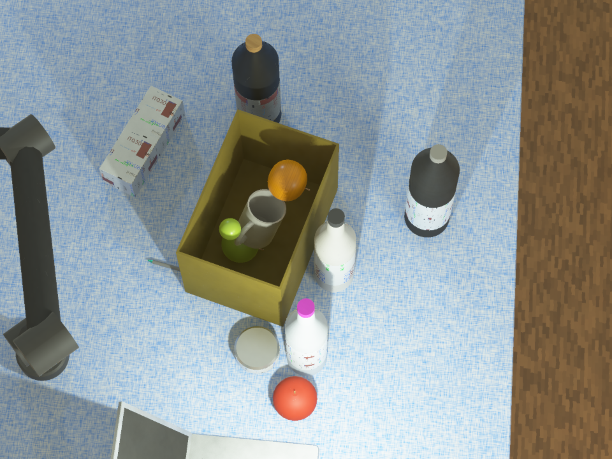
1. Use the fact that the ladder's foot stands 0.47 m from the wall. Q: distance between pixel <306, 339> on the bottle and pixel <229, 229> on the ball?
~0.25 m
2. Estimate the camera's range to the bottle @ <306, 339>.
~2.73 m
